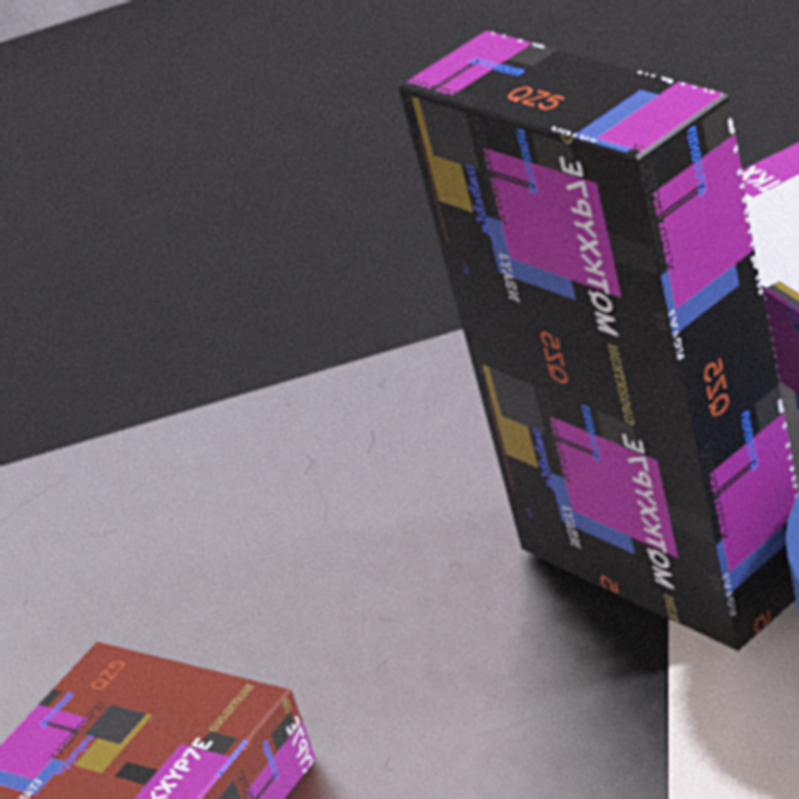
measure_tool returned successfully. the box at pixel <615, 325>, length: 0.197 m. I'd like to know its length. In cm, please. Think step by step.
Real span = 19.7 cm (as stated)
No estimate is needed, so the answer is 19.7 cm.
